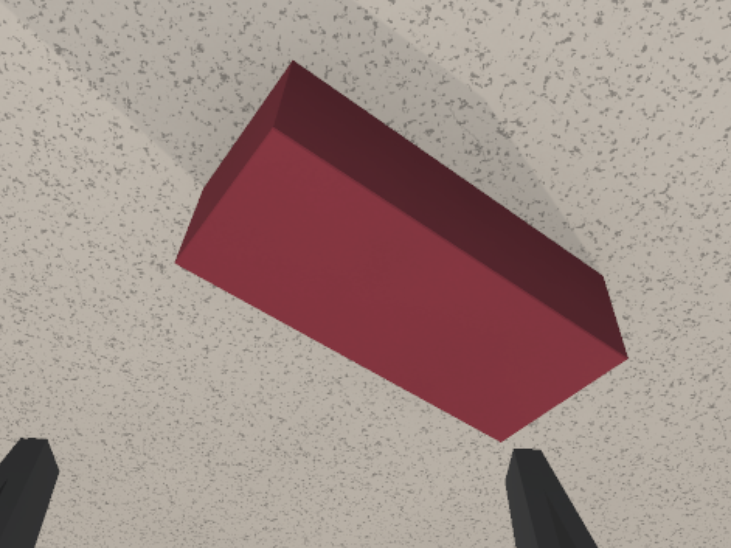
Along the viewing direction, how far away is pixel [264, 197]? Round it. About 13 centimetres from the camera.
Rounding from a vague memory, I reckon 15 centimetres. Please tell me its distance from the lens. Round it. 13 centimetres from the camera.
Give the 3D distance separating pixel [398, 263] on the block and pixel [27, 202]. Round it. Somewhere around 9 centimetres.
